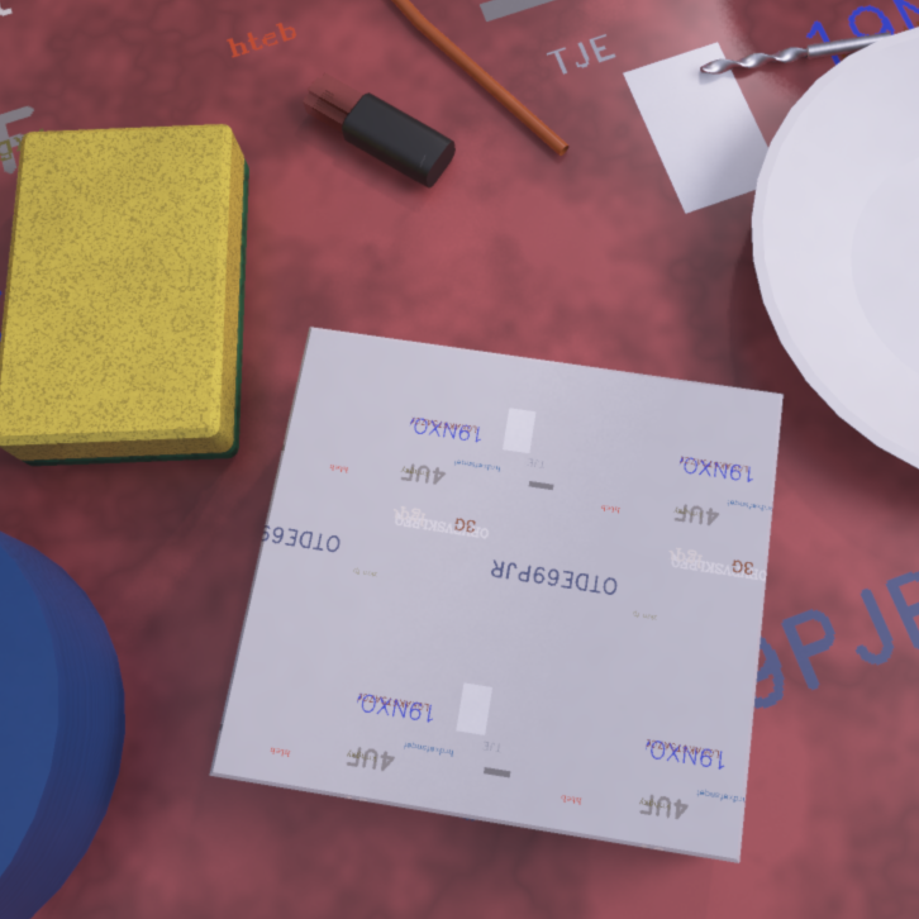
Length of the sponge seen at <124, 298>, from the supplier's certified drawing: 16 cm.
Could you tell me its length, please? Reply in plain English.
16 cm end to end.

